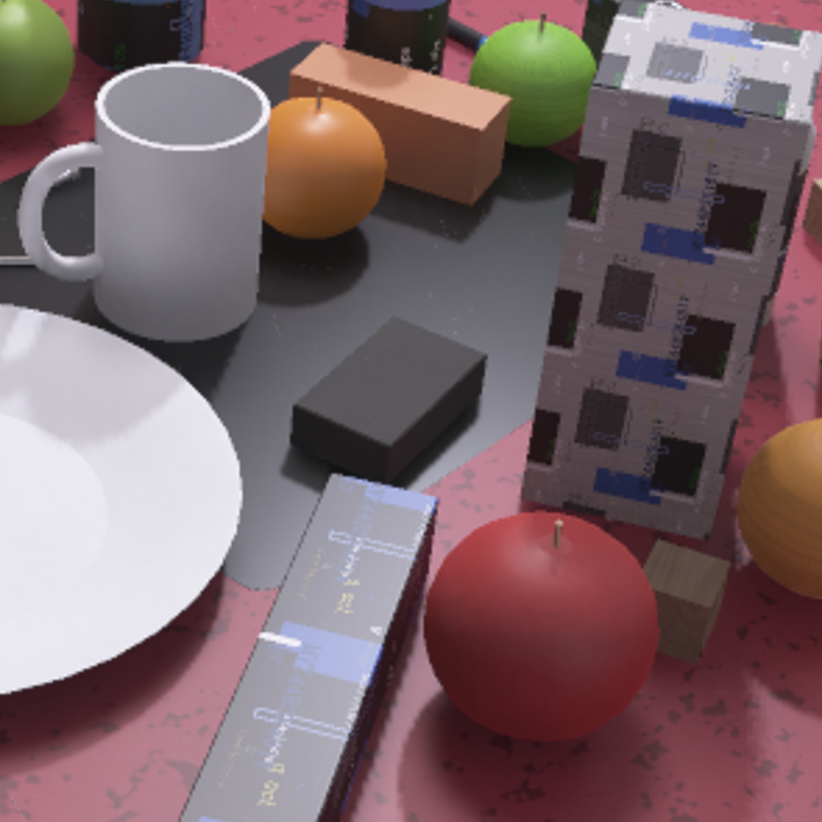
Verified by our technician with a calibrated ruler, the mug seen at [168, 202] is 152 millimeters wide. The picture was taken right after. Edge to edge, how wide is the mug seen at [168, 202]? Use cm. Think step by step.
Real size ≈ 15.2 cm (given)
So the width is 15.2 cm.
